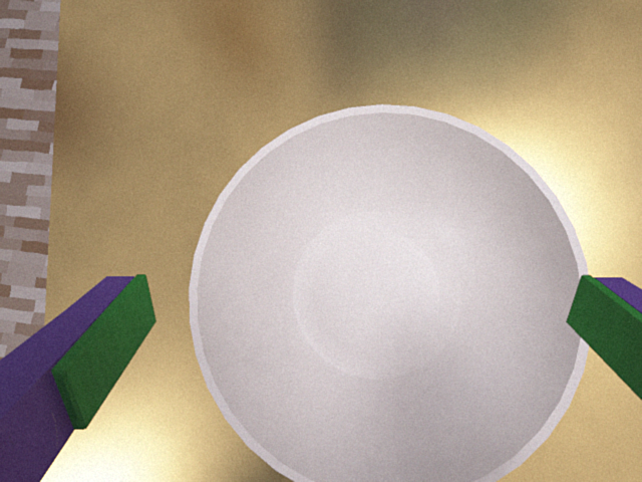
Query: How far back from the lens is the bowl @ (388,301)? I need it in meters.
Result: 0.164
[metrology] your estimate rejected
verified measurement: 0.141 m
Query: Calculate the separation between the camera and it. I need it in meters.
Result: 0.141
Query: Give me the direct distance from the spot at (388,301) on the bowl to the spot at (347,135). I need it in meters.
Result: 0.062
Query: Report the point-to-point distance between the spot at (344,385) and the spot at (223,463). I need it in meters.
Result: 0.056
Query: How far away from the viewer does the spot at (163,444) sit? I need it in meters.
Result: 0.145
